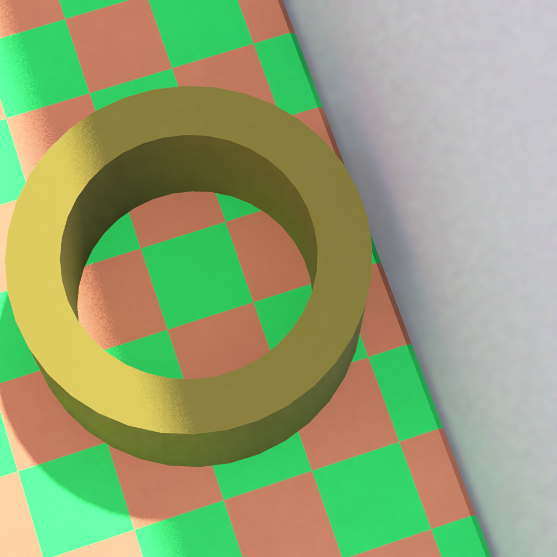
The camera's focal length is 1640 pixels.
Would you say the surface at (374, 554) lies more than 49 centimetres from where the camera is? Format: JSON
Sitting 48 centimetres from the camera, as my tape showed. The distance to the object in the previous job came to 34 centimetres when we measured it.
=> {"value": false}
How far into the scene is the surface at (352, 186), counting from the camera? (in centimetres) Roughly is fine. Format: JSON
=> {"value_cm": 47}
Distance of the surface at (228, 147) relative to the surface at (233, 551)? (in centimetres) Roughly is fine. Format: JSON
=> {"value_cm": 12}
